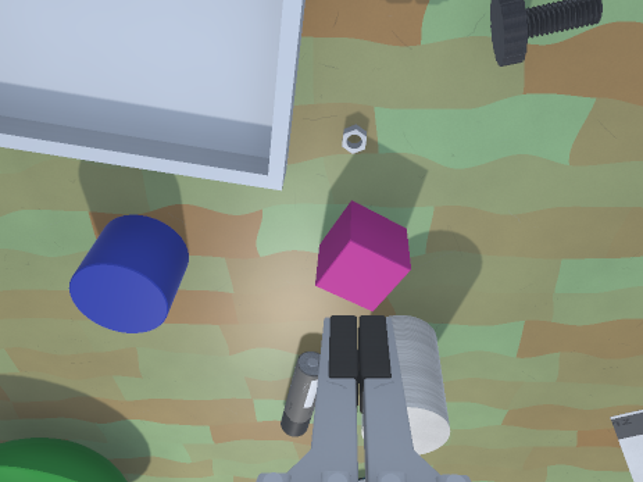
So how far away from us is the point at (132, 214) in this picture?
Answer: Approximately 24.8 centimetres.
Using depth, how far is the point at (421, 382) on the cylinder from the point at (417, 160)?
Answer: Approximately 10.6 centimetres.
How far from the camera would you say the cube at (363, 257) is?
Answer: Approximately 21.6 centimetres.
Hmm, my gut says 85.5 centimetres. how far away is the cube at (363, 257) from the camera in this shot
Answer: Approximately 21.6 centimetres.
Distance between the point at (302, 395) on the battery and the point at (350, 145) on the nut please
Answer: Approximately 15.7 centimetres.
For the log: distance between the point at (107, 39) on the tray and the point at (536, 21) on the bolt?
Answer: Approximately 15.3 centimetres.
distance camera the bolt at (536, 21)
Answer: Approximately 16.9 centimetres.
